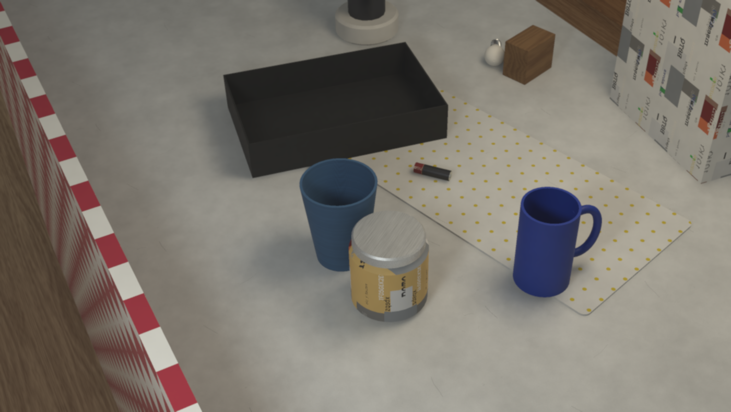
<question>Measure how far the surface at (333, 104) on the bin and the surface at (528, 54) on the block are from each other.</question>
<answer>Around 297 millimetres.</answer>
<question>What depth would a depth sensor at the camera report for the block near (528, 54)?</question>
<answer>Around 1365 millimetres.</answer>
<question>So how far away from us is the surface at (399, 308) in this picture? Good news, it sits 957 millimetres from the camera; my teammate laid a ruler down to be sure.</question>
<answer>957 millimetres.</answer>
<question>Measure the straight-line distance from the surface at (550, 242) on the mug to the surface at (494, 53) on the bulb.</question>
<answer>Around 467 millimetres.</answer>
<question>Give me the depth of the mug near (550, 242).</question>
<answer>Around 942 millimetres.</answer>
